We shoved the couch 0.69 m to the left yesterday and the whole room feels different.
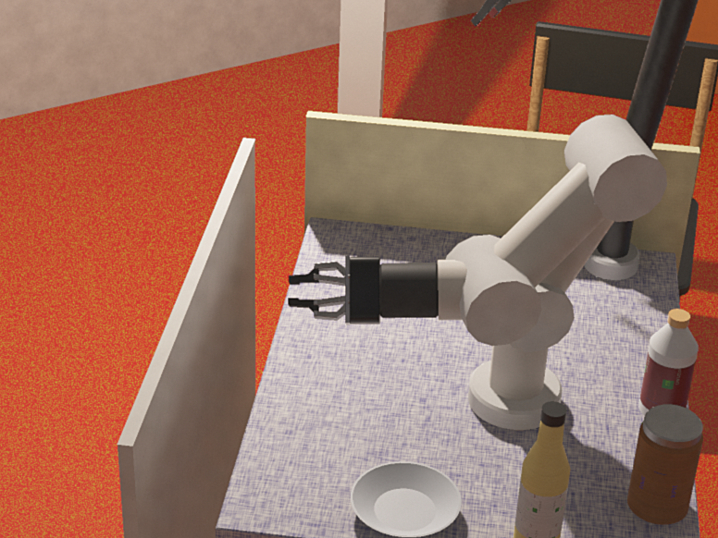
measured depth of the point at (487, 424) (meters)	2.15
